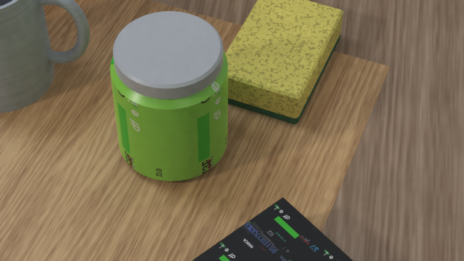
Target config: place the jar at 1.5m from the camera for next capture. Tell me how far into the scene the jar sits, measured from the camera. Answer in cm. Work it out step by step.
Real size ≈ 13.0 cm
Edge pixels: (169, 11), (169, 181)
Apparent size = 181 − 11 = 170 px
Focal length ≈ 1000 px
Depth = focal length × real size ÷ apparent size = 1000 × 13.0 ÷ 170 = 76.5 cm
